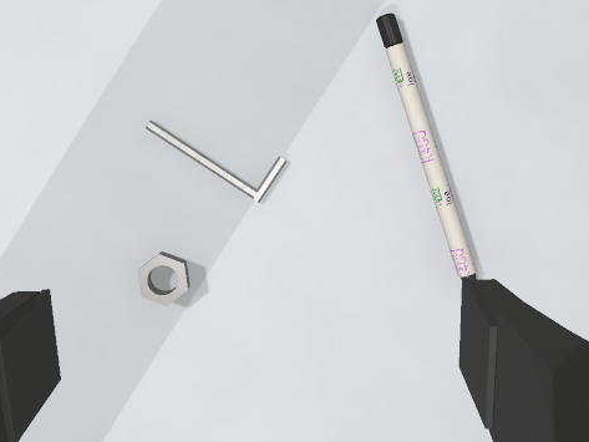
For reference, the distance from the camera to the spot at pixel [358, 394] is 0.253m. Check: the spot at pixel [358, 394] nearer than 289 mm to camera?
yes
